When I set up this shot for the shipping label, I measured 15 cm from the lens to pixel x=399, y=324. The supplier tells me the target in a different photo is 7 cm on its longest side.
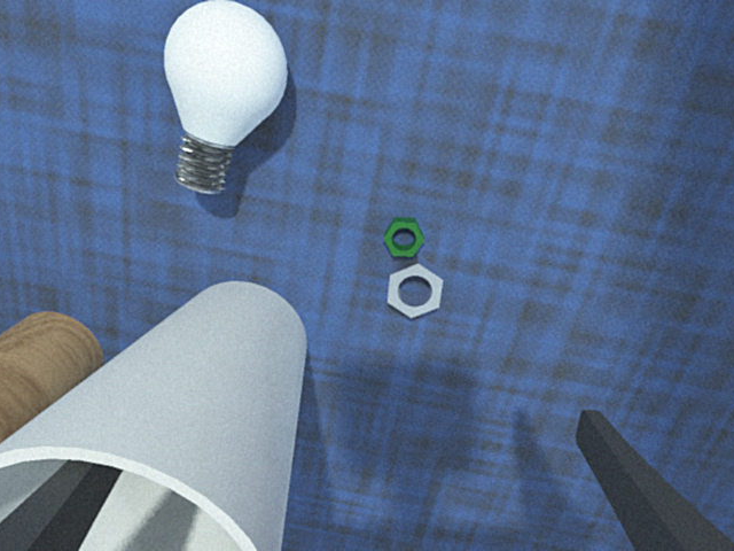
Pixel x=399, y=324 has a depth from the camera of 15 cm.
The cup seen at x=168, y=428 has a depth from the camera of 8 cm.
